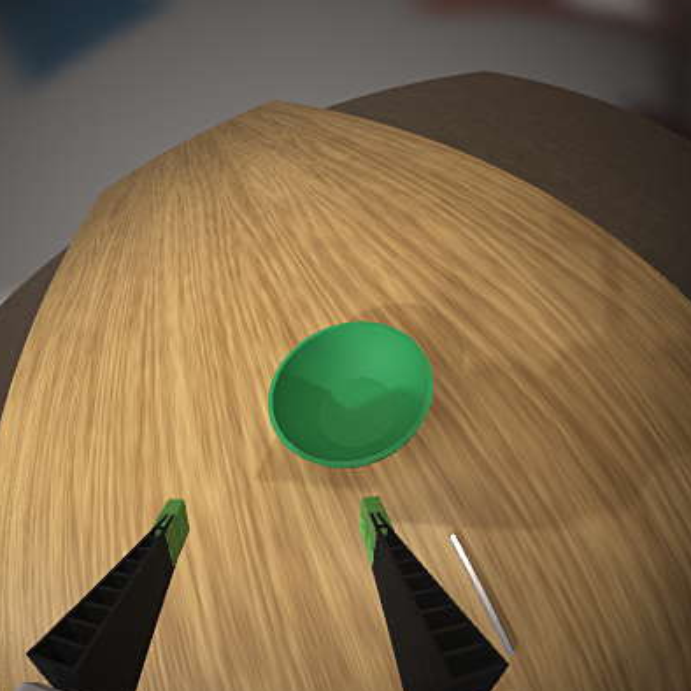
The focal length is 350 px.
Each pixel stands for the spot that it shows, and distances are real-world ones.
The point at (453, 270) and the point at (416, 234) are 65 millimeters apart.
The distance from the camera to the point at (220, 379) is 261 millimeters.
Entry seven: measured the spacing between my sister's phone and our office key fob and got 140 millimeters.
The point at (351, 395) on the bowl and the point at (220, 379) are 110 millimeters apart.
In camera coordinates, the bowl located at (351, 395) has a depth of 222 millimeters.
